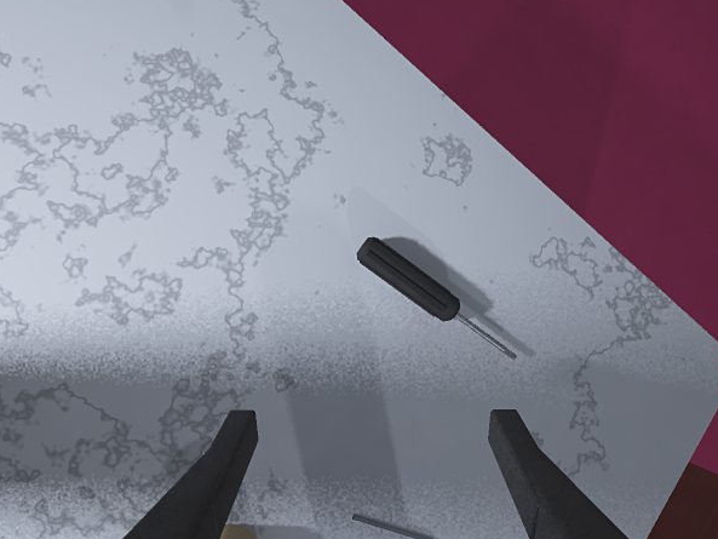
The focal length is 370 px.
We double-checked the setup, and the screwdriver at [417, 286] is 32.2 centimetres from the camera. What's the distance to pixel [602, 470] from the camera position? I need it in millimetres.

365

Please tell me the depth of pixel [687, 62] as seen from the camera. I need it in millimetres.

1585

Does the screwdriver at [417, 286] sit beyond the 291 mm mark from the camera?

Yes

